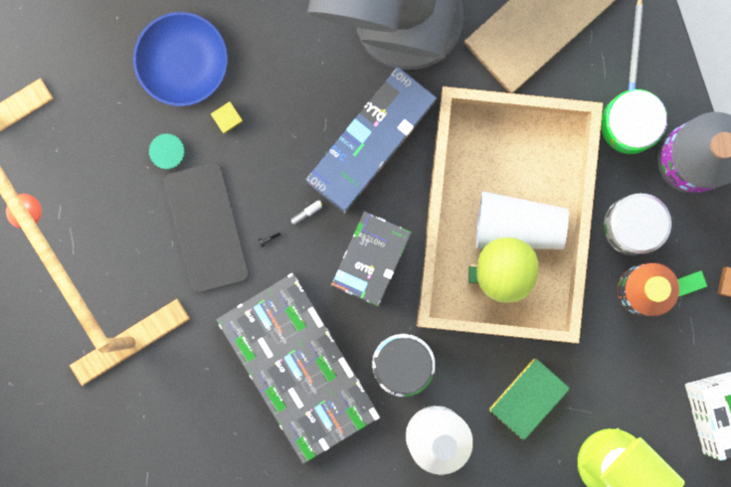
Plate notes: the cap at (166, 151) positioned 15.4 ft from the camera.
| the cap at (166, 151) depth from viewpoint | 15.4 ft |
